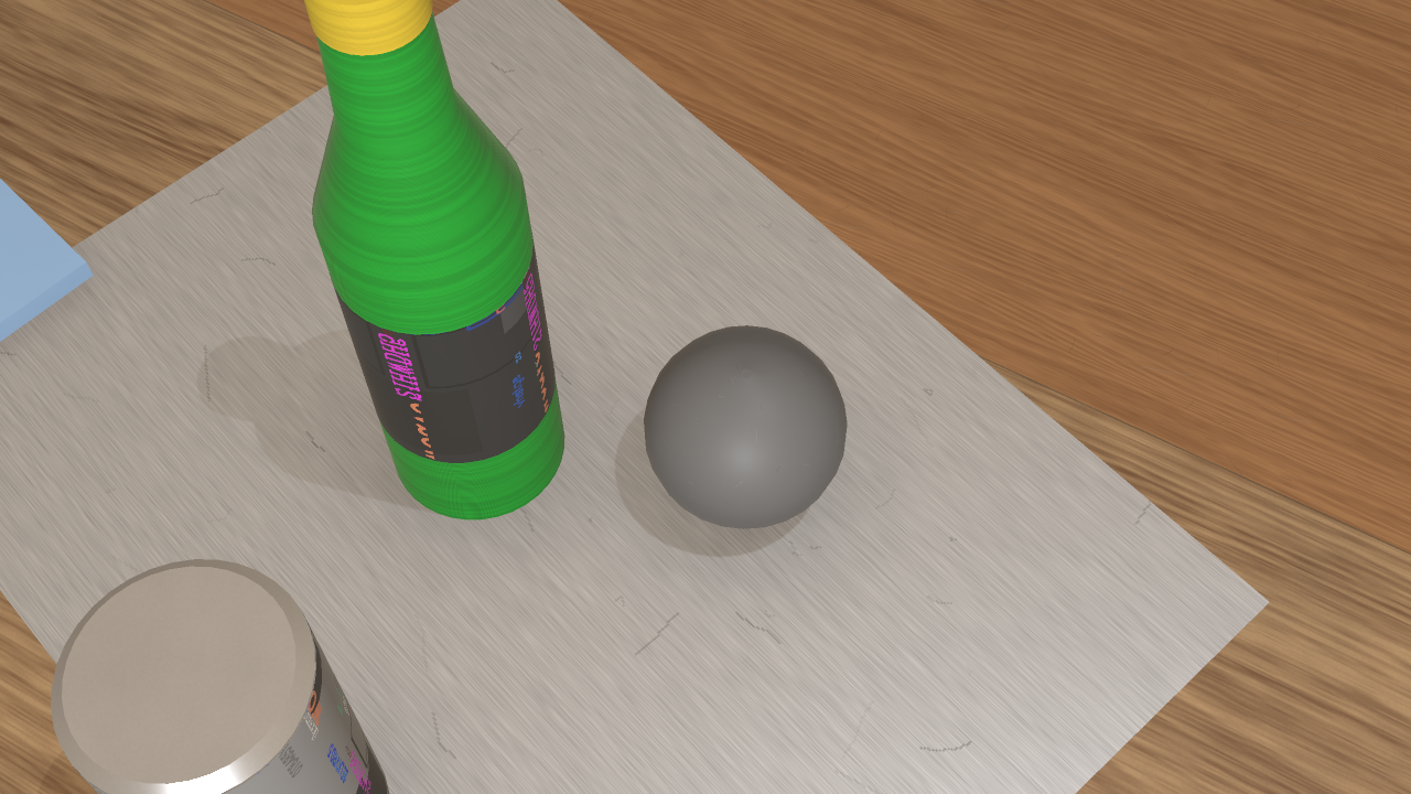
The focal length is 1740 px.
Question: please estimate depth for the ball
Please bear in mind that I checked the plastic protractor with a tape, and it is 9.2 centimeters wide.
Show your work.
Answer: Physical size ≈ 6.4 cm
Opposite edges: (645, 415), (844, 438)
Size in pixels = sqrt((844 - 645)^2 + (438 - 415)^2) = 200 px
Depth = focal length * physical size / size in pixels = 1740 * 6.4 / 200 = 55.7 cm
